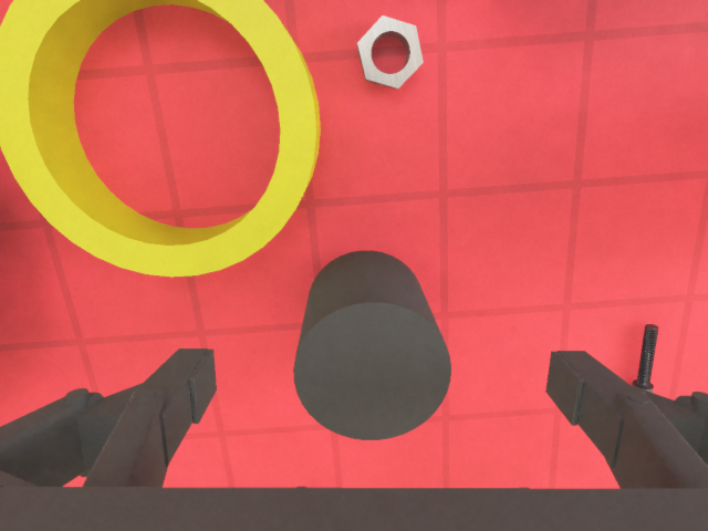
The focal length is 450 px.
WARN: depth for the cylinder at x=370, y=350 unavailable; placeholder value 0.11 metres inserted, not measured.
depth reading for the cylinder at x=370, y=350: 0.13 metres
